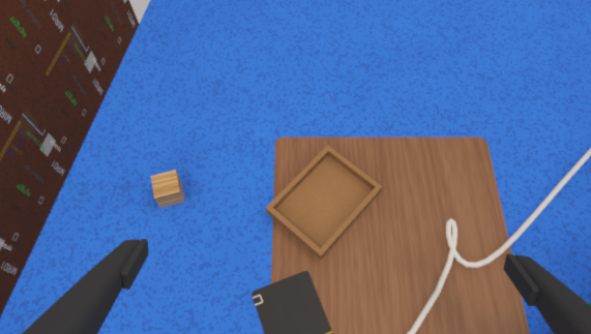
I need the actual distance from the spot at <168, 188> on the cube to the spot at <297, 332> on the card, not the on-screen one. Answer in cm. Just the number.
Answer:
17.3
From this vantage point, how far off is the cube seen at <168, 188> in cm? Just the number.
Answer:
44.2
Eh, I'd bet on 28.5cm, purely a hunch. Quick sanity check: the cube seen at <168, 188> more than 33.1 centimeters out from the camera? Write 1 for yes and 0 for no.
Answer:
1
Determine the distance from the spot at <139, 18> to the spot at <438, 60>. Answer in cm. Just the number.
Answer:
150.8
